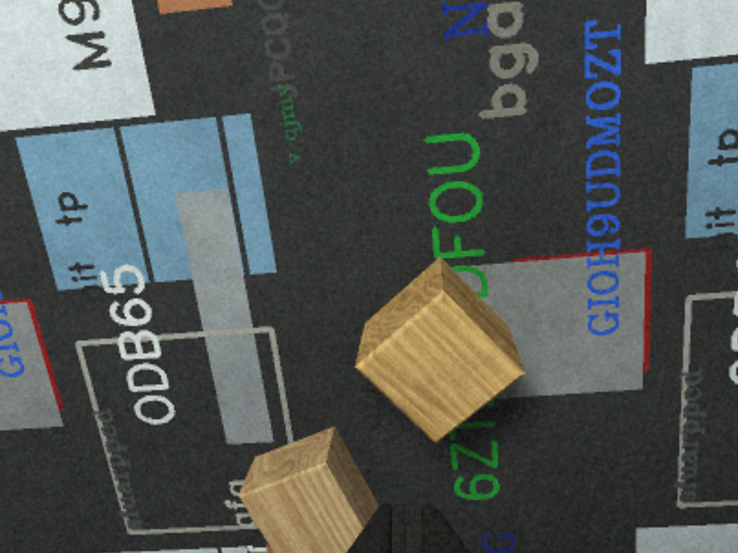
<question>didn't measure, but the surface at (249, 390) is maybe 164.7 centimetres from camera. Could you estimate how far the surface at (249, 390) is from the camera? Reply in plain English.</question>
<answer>The z-distance from the camera to the surface at (249, 390) is 21.2 centimetres.</answer>
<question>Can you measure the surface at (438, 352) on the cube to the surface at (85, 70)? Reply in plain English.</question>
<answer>Straight-line distance, the surface at (438, 352) on the cube to the surface at (85, 70): 13.3 centimetres.</answer>
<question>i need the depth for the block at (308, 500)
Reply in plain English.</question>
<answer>The block at (308, 500) has a depth from the camera of 19.7 centimetres.</answer>
